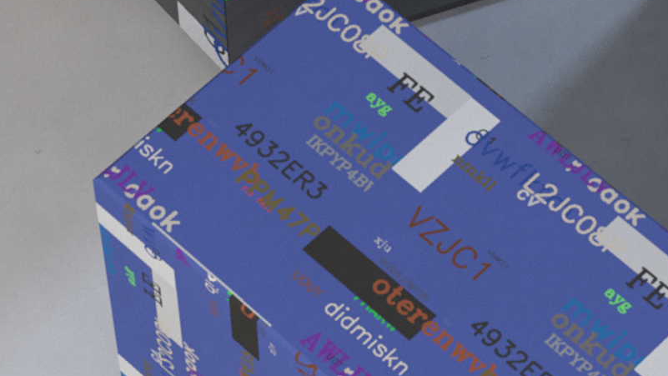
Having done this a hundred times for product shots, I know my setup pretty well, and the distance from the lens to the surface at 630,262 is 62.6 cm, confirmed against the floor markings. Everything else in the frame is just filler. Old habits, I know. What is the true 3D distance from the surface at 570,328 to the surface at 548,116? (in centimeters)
around 24.6 centimeters

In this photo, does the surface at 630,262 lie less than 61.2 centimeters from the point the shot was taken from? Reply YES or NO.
NO

